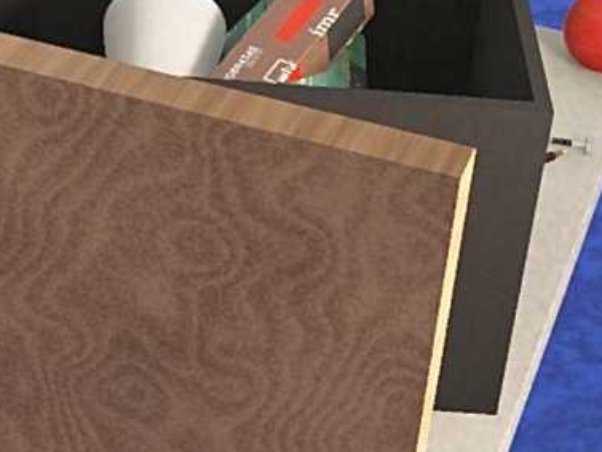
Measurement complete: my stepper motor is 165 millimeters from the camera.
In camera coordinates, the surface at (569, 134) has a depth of 1512 millimeters.
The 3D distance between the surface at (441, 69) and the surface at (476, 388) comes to 263 millimeters.
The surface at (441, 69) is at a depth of 1371 millimeters.
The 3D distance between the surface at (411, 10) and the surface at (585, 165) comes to 217 millimeters.
